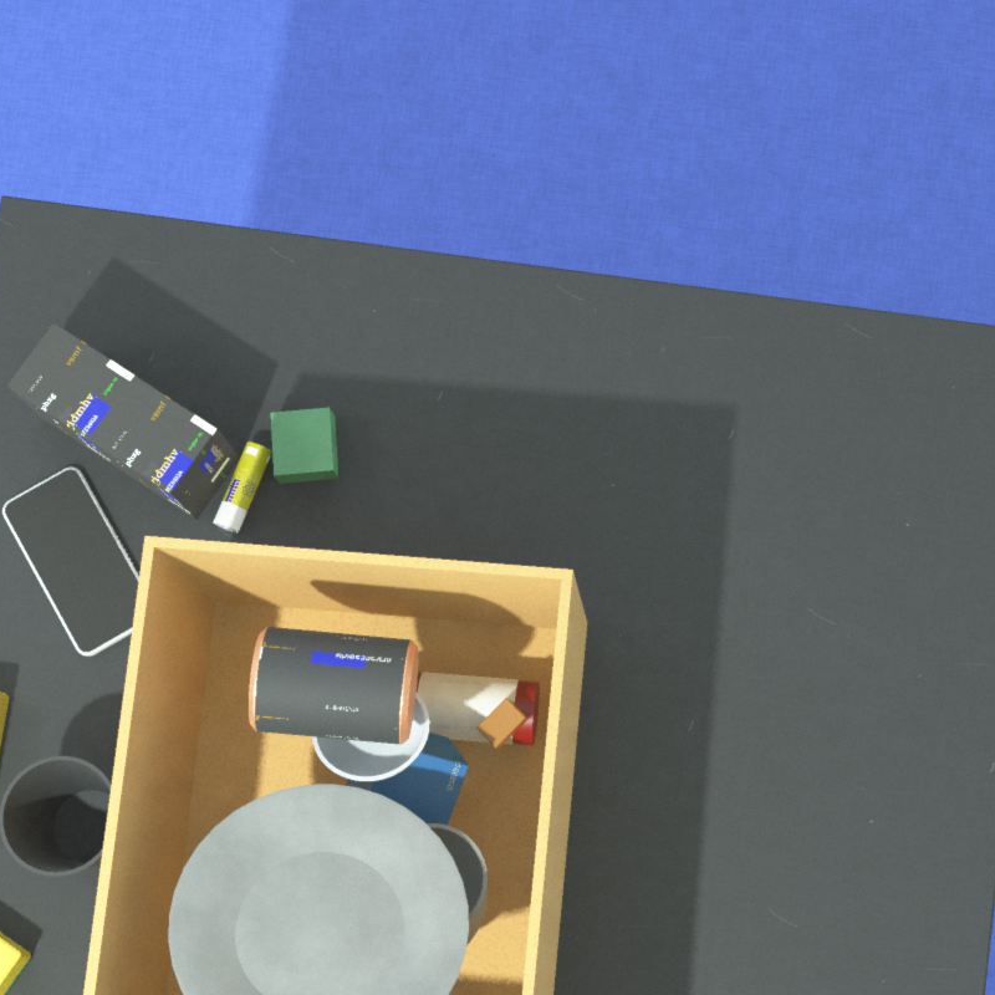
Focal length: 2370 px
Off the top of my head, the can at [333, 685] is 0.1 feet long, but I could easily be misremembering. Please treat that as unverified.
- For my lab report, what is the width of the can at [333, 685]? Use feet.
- Looks like 0.2 feet.
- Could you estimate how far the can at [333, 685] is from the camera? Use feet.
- Approximately 5.4 feet.
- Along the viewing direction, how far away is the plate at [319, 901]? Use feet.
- Roughly 5.4 feet from the viewpoint.
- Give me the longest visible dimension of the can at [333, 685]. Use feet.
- Looks like 0.4 feet.
